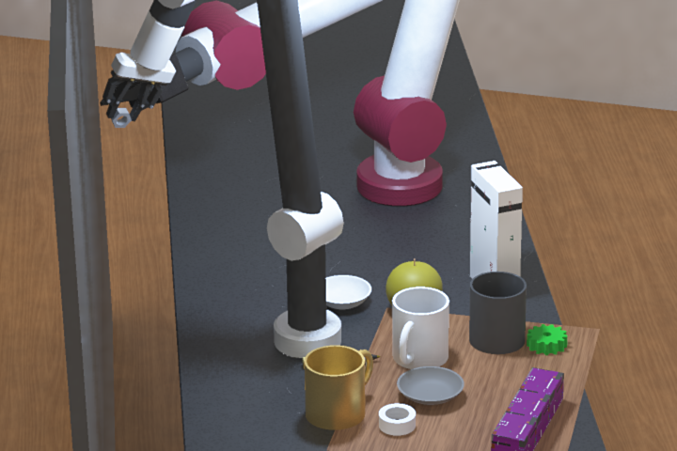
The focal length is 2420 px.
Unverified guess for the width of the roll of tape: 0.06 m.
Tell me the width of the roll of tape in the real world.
The width across the roll of tape works out to 0.05 m.
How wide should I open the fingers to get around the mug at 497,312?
The physical width of the mug at 497,312 comes out to 0.08 m.
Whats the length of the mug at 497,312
The span of the mug at 497,312 along its longest direction is 0.12 m.
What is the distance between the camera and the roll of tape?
The camera sees the roll of tape at a depth of 3.17 m.
